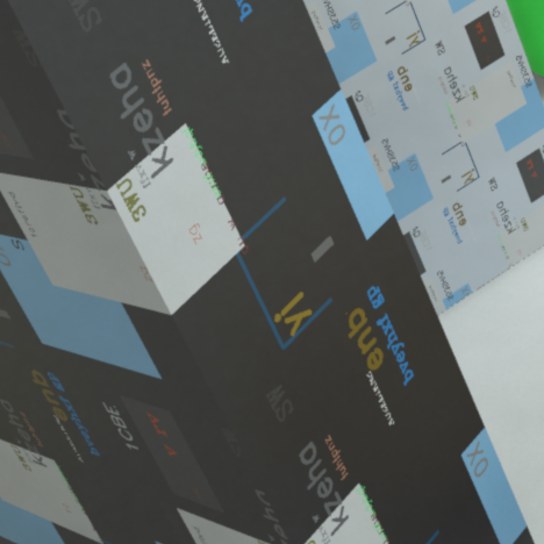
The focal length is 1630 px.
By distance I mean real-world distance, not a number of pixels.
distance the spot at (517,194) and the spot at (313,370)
about 18.2 centimetres
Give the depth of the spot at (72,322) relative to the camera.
about 35.5 centimetres
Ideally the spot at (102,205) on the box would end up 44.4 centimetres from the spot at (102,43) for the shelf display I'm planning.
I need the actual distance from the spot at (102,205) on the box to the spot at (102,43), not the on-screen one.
about 3.1 centimetres
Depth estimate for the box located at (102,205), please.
about 31 centimetres
